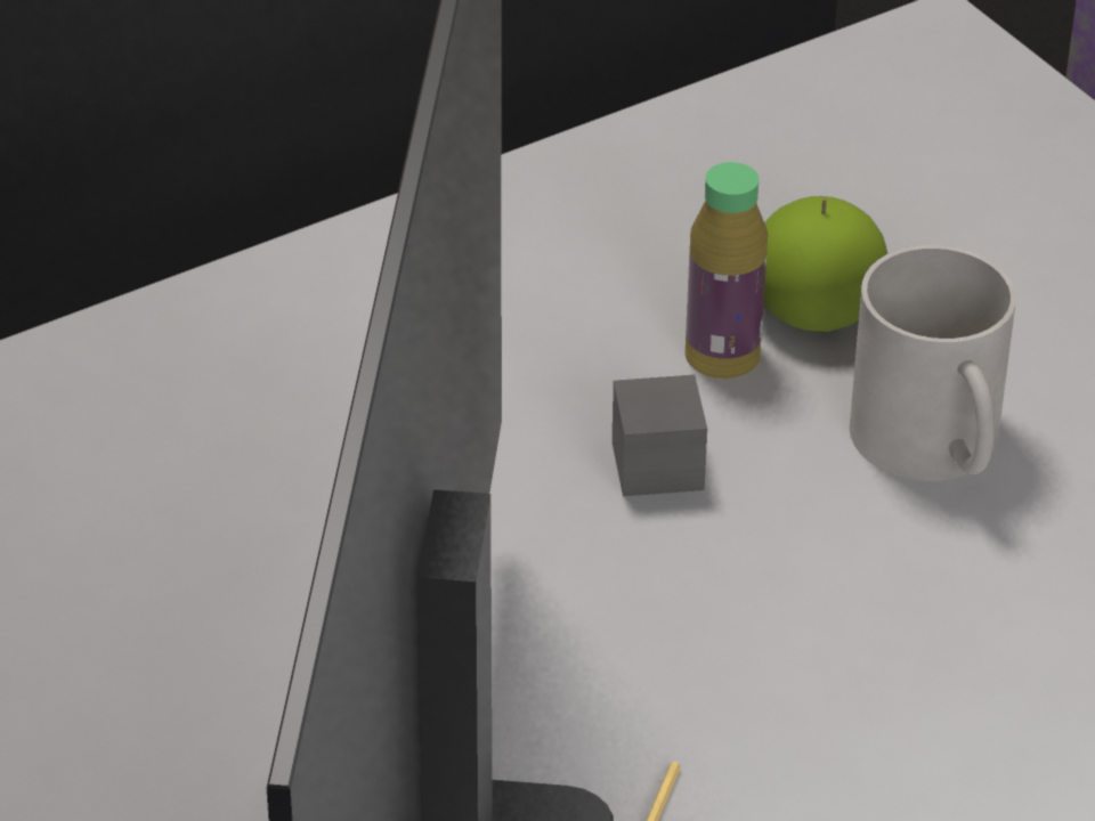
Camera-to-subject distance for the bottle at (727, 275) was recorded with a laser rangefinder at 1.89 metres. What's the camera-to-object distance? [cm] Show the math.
Depth = 189.0 cm (as stated)
So the depth is 189.0 cm.
